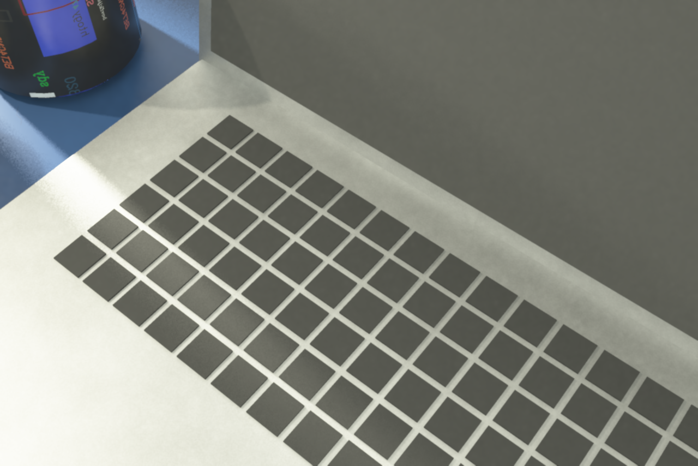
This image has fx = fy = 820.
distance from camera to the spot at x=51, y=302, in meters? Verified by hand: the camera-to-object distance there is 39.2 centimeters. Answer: 0.392 m.
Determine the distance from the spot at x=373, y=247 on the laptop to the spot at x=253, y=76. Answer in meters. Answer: Around 0.131 m.
